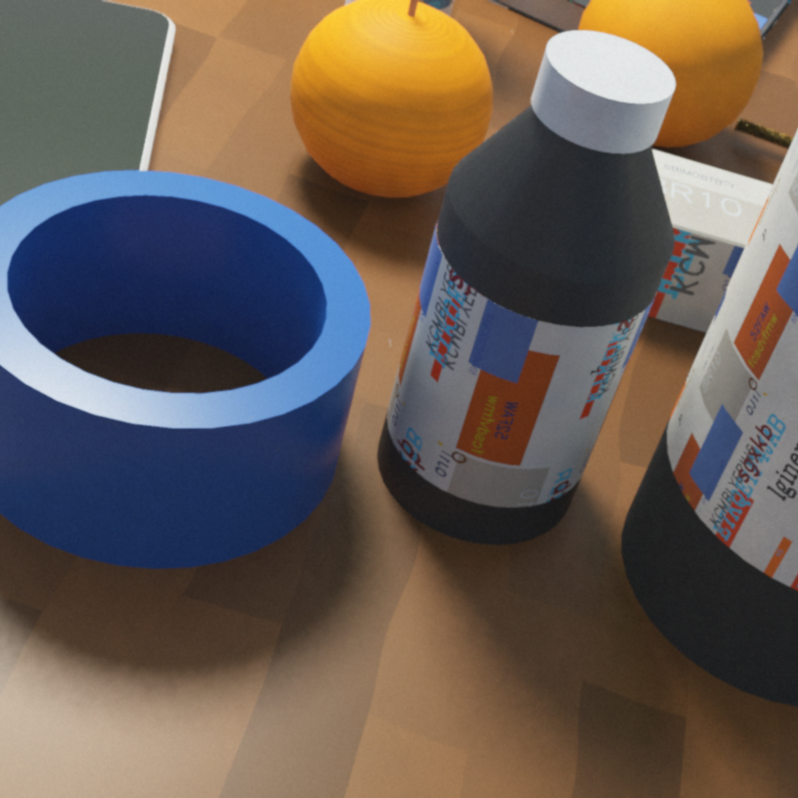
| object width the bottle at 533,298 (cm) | 5 |
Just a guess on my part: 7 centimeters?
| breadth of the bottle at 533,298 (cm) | 5 |
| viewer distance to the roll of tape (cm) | 31 |
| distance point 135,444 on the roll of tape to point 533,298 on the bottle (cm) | 9 |
